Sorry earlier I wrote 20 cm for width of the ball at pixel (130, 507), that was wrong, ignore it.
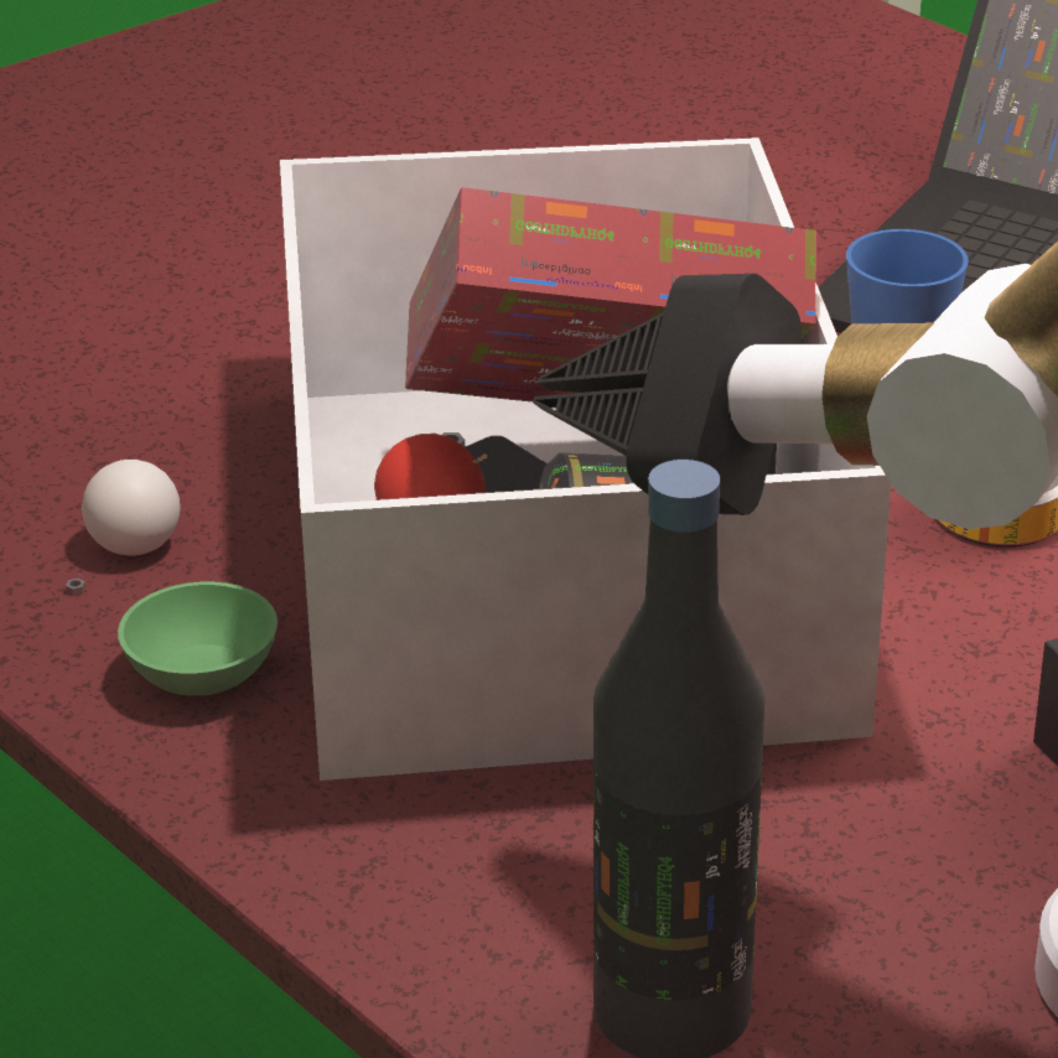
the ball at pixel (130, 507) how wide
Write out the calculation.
Distance: about 158.8 cm
Edges: (96, 541), (165, 473)
Size in pixels = sqrt((165 - 96)^2 + (541 - 473)^2) = 97 px
Focal length: about 2720 px
True size = distance * size in pixels / focal length = 158.8 * 97 / 2720 = 5.7 cm
